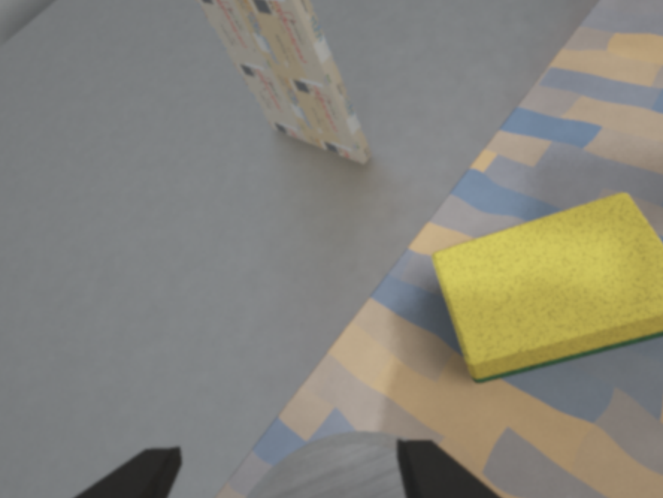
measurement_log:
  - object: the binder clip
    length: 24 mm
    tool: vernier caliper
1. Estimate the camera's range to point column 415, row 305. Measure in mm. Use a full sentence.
The range from the camera to point column 415, row 305 is 256 mm.
